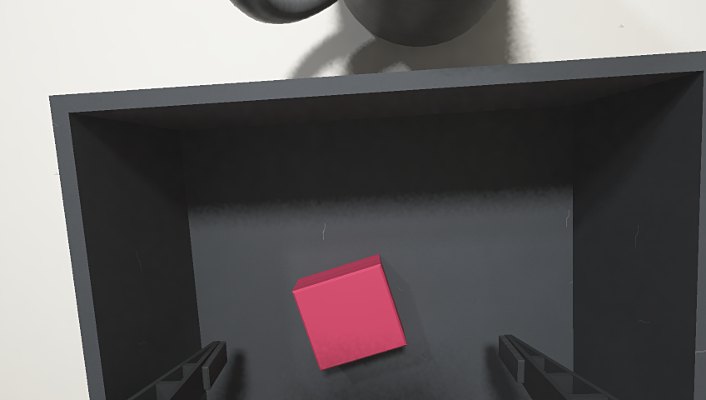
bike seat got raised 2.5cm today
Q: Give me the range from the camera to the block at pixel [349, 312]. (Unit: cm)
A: The distance between the lens and the block at pixel [349, 312] is 15.8 cm.
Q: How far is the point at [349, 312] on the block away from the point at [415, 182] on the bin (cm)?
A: Going straight from the point at [349, 312] on the block to the point at [415, 182] on the bin covers 6.2 cm.
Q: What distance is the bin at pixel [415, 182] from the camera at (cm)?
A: In camera coordinates, the bin at pixel [415, 182] has a depth of 17 cm.
